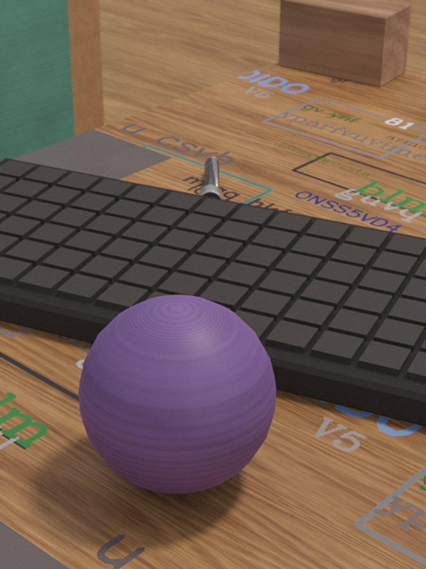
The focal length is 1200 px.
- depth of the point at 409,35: 126 inches
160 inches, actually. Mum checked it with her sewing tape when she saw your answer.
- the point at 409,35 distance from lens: 160 inches
